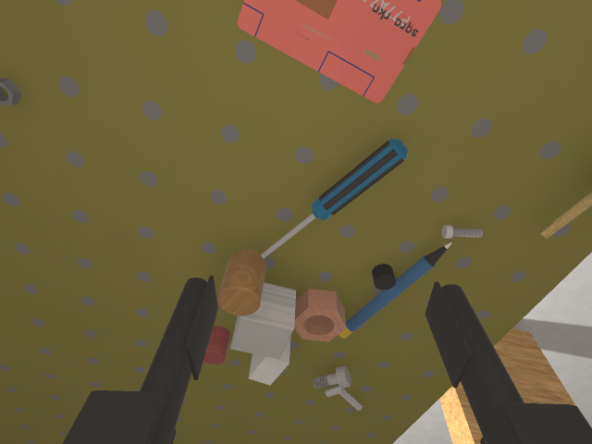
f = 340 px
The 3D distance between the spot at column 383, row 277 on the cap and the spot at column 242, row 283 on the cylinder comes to 102 mm.
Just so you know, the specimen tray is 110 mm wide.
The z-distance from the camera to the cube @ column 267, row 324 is 243 mm.
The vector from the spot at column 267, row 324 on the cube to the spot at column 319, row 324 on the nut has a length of 61 mm.
